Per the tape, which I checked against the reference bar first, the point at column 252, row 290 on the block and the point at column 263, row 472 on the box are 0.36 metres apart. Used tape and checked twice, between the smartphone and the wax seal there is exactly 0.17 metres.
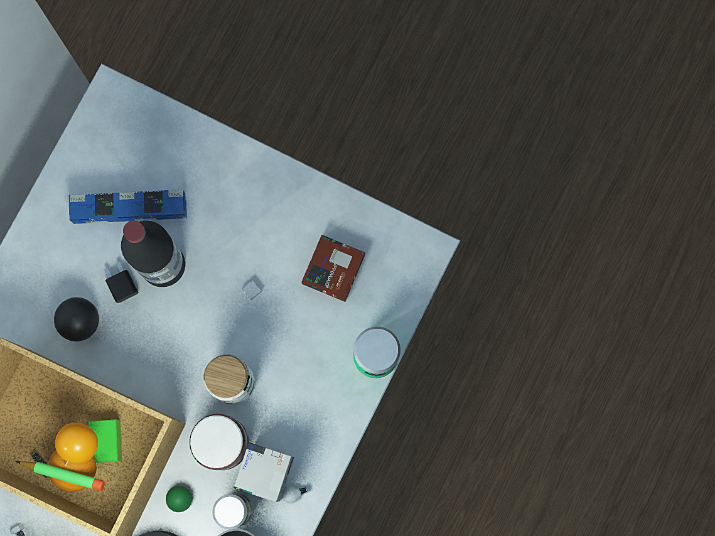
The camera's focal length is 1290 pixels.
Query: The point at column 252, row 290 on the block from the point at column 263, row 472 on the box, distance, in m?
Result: 0.36
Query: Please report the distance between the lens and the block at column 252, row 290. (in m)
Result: 2.41
